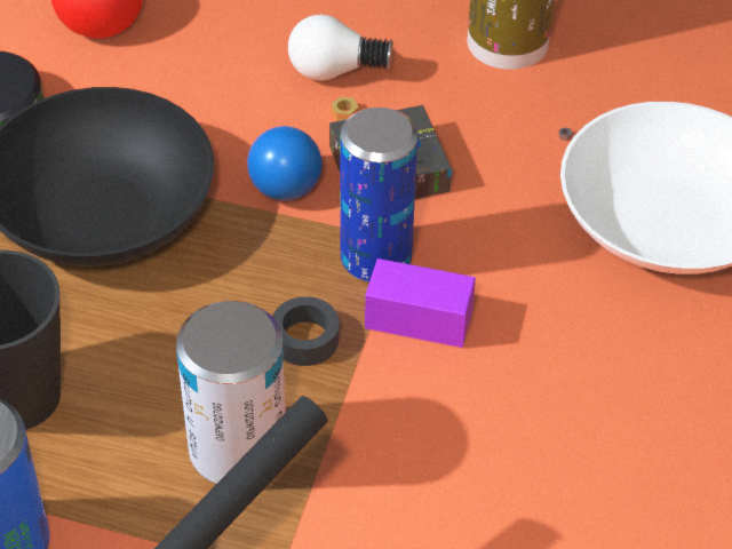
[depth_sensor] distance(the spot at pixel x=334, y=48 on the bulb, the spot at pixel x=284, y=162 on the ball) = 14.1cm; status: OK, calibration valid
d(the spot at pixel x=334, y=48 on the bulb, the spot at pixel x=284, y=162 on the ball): 14.1cm
